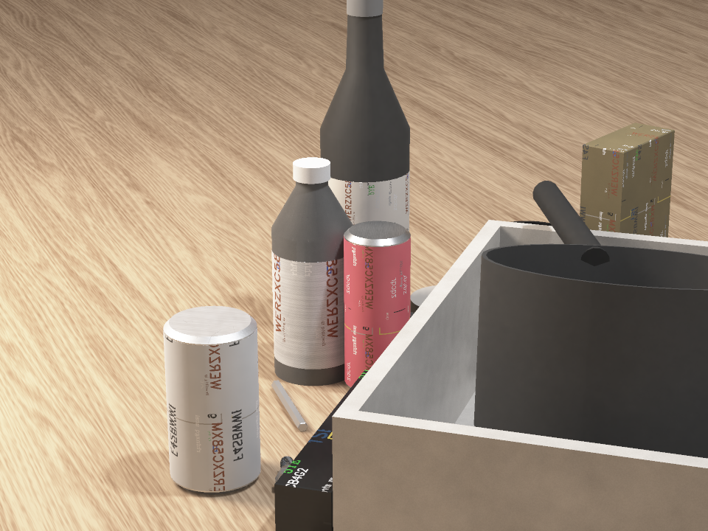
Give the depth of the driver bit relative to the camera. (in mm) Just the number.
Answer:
1327
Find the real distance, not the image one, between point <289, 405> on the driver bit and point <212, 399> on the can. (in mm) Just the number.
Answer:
161
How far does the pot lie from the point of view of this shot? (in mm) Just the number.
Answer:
1027
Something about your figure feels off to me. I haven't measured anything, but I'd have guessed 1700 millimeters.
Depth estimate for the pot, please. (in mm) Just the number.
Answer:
1027
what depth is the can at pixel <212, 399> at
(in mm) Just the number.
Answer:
1174
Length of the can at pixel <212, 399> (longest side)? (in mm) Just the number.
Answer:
134
